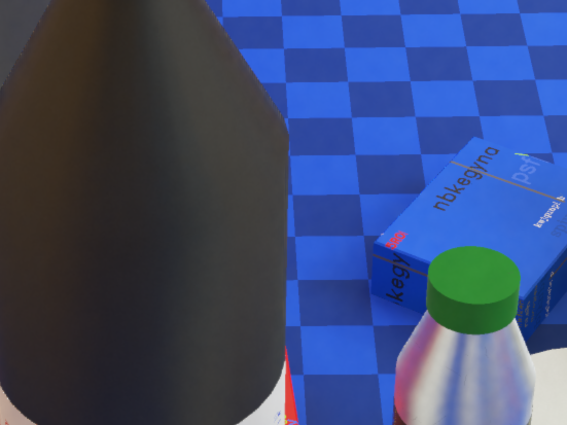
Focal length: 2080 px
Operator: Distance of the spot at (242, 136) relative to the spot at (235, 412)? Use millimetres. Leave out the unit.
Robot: 88
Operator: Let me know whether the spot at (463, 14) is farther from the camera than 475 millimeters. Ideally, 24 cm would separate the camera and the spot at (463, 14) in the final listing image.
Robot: Yes.
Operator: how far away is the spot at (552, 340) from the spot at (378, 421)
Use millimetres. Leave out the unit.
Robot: 89
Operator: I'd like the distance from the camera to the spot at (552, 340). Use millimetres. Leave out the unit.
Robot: 869
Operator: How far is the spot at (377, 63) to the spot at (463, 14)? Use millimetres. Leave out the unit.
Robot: 64
